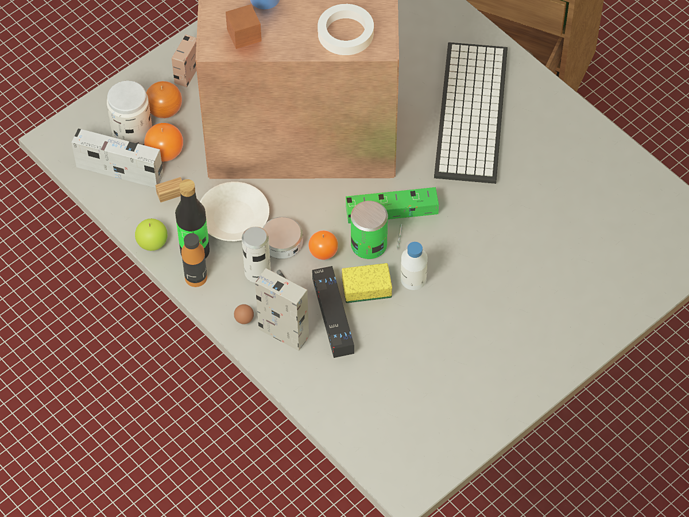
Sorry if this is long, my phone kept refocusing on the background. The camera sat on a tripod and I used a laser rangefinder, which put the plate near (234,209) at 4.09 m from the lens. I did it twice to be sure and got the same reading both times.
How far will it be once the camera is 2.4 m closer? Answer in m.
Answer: That comes to 1.69 m.
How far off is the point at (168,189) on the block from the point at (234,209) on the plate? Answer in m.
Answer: I get 0.14 m.
